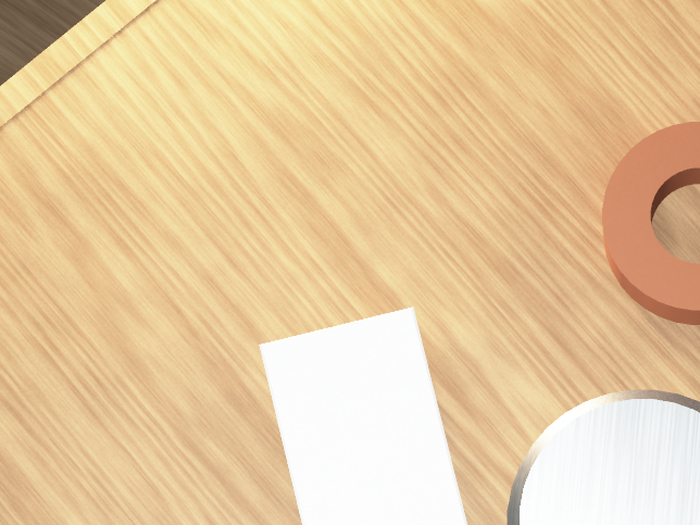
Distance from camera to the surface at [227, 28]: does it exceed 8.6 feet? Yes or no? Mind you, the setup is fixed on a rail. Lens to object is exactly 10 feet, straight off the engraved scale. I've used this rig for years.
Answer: Yes.
